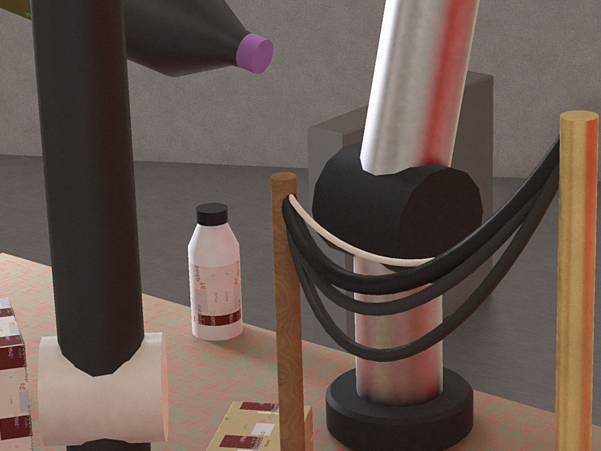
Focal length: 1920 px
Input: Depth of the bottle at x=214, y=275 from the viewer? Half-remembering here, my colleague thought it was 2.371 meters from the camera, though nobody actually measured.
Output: 1.796 meters
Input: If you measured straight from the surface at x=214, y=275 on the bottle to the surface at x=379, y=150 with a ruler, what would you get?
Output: 0.323 meters
